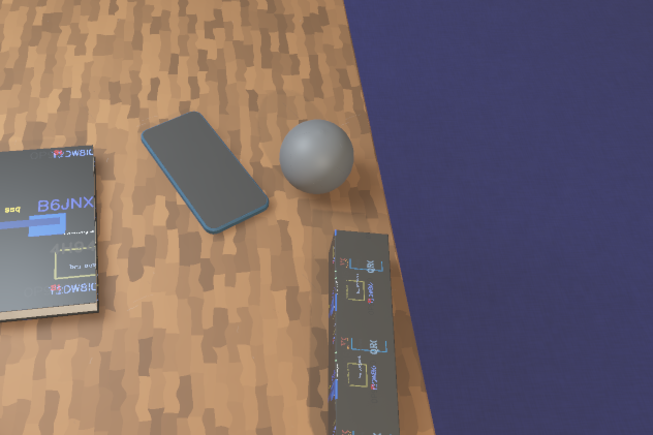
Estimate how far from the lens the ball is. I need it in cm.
61.5 cm.
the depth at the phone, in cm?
66.8 cm.
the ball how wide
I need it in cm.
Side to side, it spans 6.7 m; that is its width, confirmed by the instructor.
About 6.7 cm, going by the photo. Is 6.7 m a typo?
